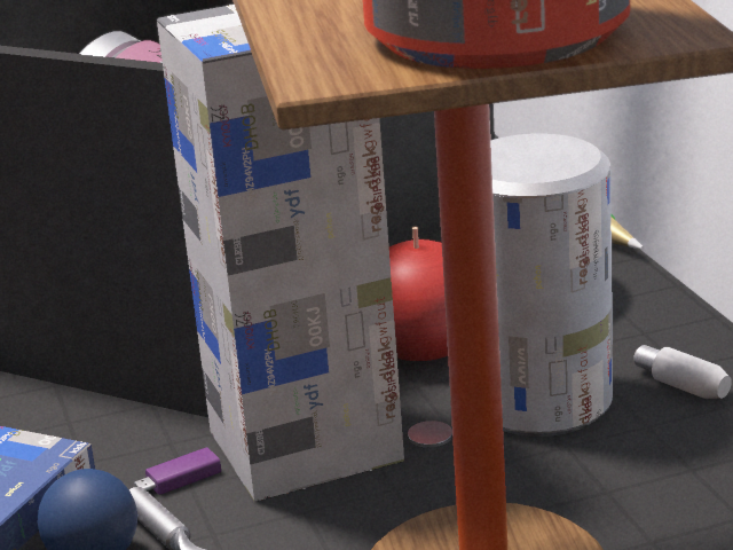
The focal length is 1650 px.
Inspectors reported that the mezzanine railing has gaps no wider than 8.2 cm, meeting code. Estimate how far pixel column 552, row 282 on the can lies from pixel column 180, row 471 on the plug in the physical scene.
18 cm
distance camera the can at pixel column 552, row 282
69.8 cm
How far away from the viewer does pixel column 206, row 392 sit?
74.6 cm
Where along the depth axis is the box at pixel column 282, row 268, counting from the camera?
66.4 cm
